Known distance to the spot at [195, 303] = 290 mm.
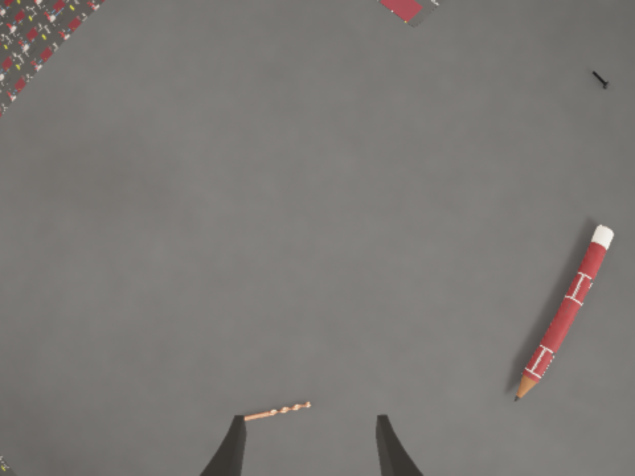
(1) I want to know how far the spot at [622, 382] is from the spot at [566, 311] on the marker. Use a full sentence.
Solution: Between the spot at [566, 311] on the marker and the spot at [622, 382], the distance is 111 mm.
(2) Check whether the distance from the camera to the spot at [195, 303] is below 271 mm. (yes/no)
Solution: no
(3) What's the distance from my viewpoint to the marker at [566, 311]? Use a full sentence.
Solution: Along the camera's viewing axis, the marker at [566, 311] is 269 mm out.
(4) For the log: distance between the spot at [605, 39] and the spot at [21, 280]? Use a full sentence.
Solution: In the real scene, the spot at [605, 39] and the spot at [21, 280] are separated by 573 mm, point to point.
